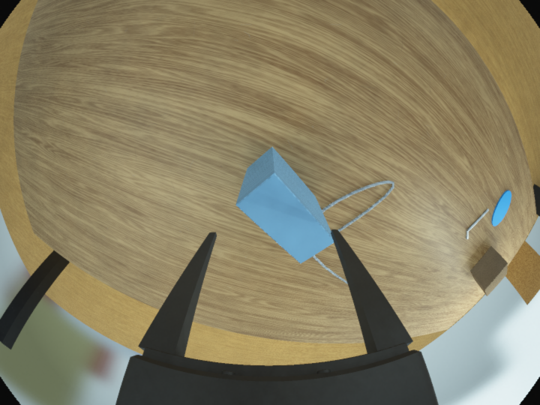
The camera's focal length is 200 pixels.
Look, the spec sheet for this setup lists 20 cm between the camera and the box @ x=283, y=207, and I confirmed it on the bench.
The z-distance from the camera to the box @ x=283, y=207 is 20 cm.
